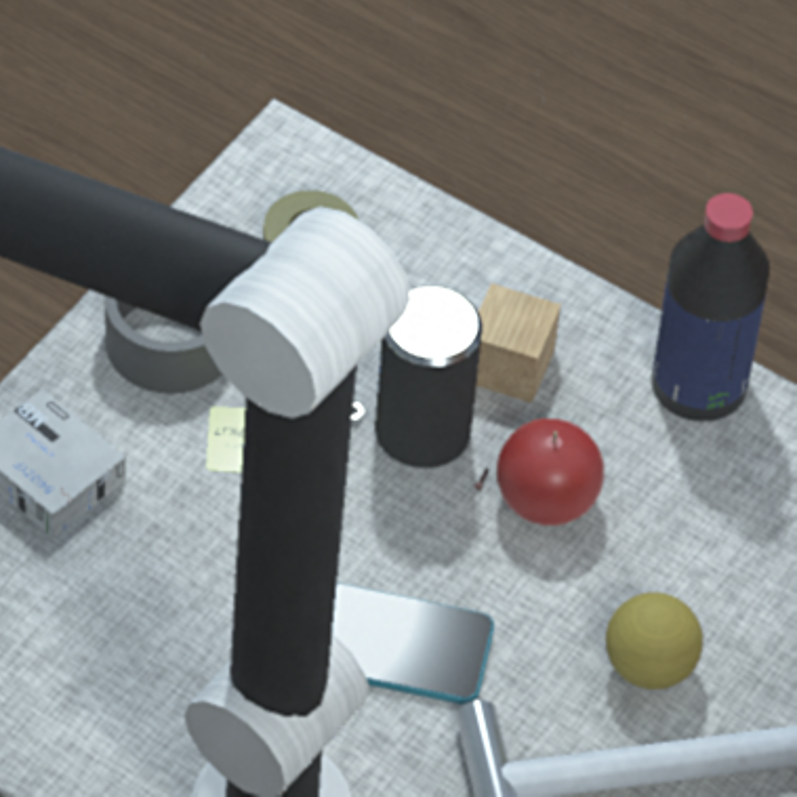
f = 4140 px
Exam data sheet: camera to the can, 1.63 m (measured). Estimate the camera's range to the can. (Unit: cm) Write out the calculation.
Distance from the camera = 163.0 cm (your figure)
No estimate is needed, so the answer is 163.0 cm.
